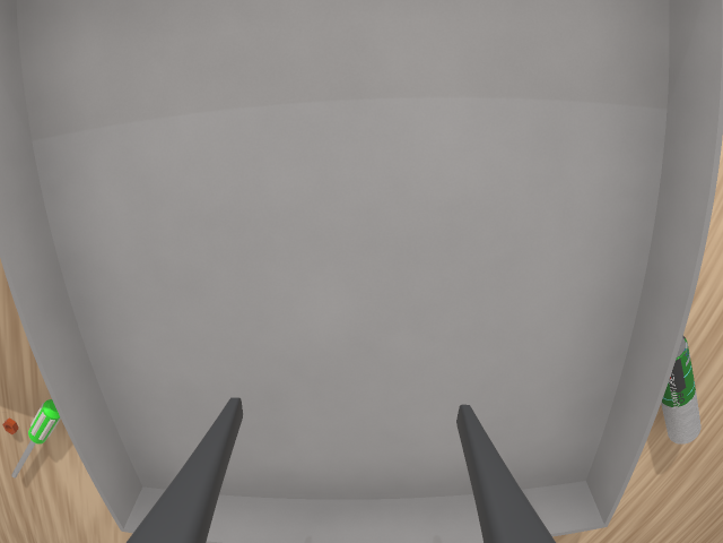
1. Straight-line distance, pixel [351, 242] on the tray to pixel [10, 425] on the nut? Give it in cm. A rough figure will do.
25 cm
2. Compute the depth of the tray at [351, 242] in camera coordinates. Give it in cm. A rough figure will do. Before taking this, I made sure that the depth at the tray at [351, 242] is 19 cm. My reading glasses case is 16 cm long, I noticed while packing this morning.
19 cm
